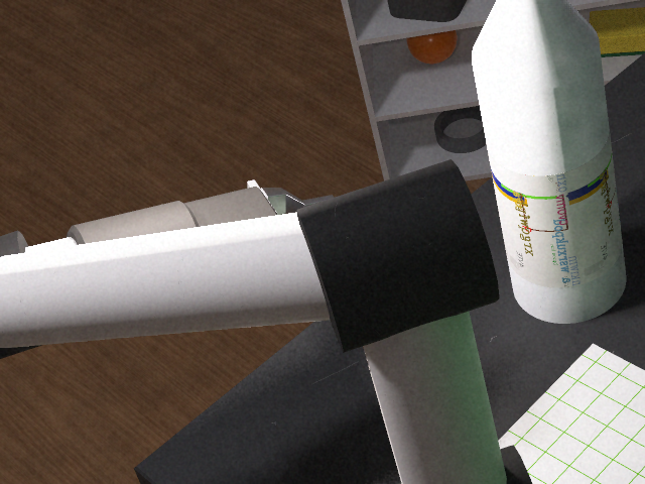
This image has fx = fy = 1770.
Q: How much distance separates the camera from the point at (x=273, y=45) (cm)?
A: Somewhere near 321.1cm.
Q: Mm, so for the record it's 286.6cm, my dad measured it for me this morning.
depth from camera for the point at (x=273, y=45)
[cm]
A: Depth: 286.6cm.
